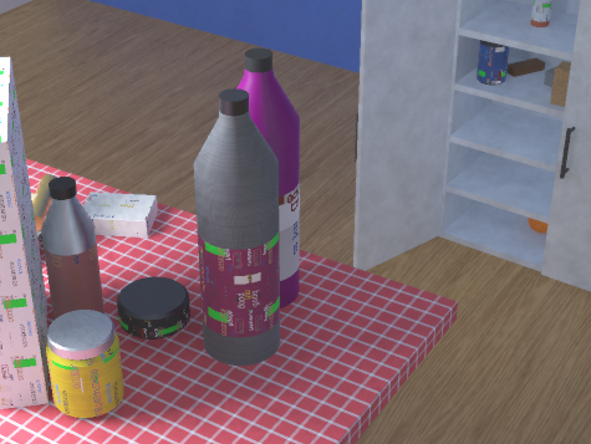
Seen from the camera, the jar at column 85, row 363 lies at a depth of 1121 millimeters.
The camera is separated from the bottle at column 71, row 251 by 1223 millimeters.
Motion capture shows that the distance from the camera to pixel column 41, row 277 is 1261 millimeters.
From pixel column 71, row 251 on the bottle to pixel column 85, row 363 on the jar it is 151 millimeters.
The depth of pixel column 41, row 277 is 1261 millimeters.
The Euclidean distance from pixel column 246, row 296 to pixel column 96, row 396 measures 186 millimeters.
